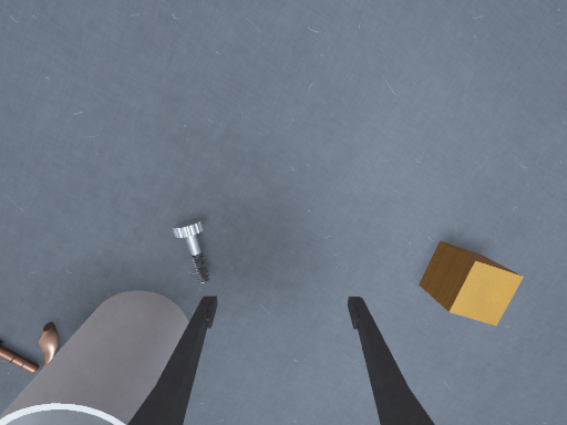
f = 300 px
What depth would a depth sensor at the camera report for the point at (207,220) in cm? 21
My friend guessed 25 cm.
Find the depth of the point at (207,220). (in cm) 21
